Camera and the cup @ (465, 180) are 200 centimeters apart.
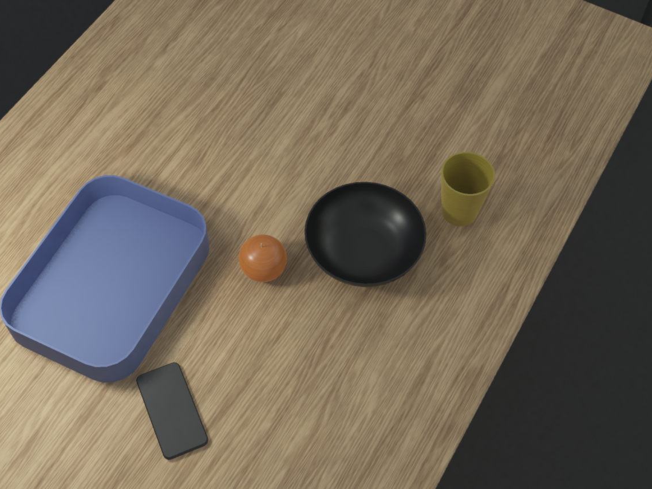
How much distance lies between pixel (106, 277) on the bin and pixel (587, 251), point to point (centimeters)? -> 159 centimeters.
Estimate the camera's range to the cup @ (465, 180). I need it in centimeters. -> 200 centimeters.
